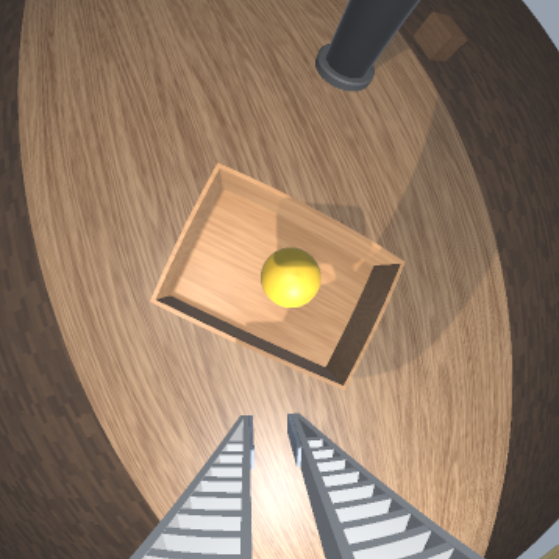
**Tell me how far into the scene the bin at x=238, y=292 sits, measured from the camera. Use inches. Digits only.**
13.9

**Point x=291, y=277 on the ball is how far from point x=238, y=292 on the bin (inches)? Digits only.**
3.4

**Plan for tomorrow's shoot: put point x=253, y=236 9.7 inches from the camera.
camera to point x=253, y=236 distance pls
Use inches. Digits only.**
14

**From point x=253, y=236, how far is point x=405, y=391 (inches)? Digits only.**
12.1

